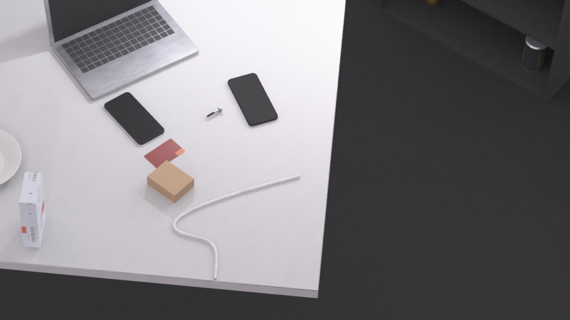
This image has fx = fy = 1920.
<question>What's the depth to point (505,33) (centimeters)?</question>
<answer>610cm.</answer>
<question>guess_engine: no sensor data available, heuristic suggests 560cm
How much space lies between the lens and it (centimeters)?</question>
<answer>610cm.</answer>
